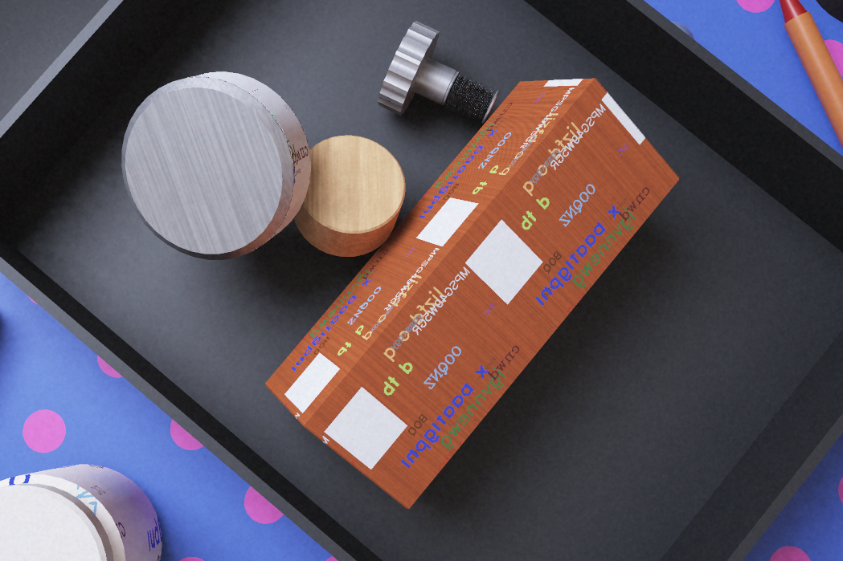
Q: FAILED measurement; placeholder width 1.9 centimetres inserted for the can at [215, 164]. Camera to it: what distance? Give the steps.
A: True size ≈ 8.7 cm
Opposite edges: (126, 188), (307, 143)
Size in the image = √((307 - 126)² + (188 - 143)²) = 187 px
Focal length ≈ 970 px
Depth = focal length × true size / size in the image = 970 × 8.7 / 187 = 45.1 cm
